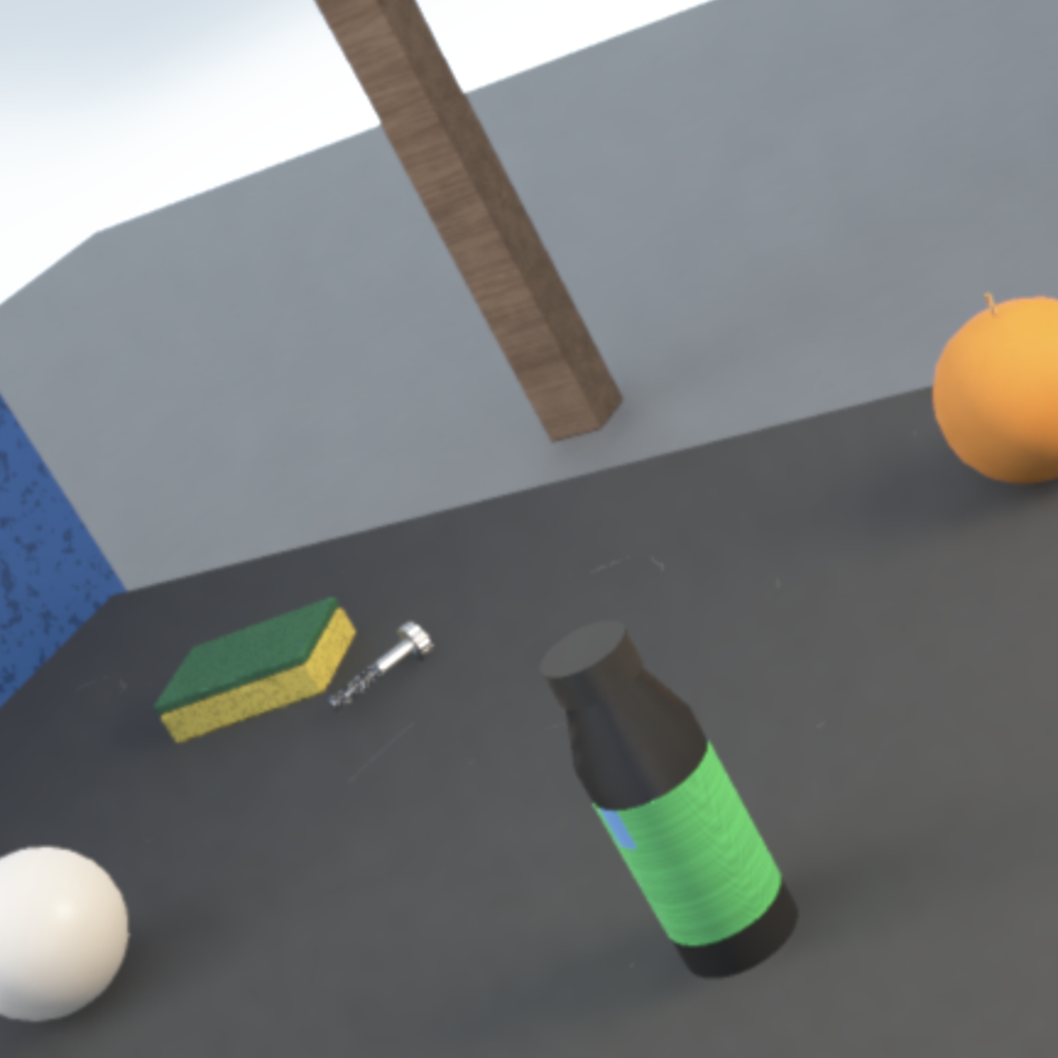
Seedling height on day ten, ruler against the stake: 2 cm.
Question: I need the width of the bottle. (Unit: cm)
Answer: Maybe 4.1 cm.

